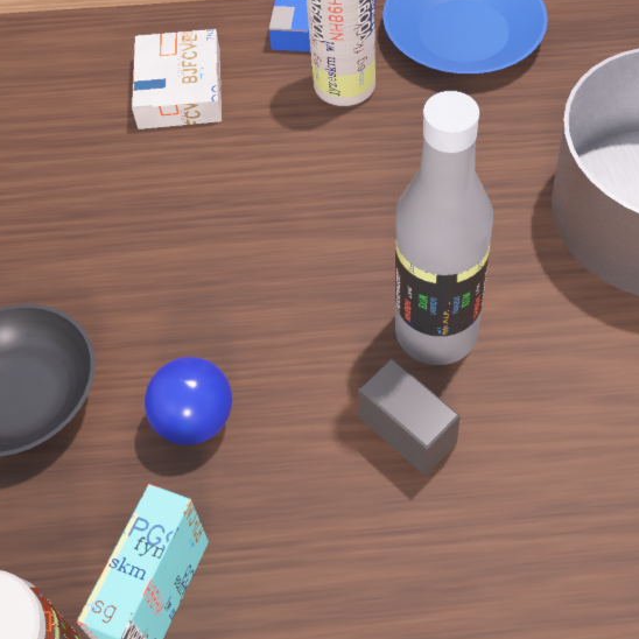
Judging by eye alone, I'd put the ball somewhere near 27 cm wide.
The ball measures 5 cm across.
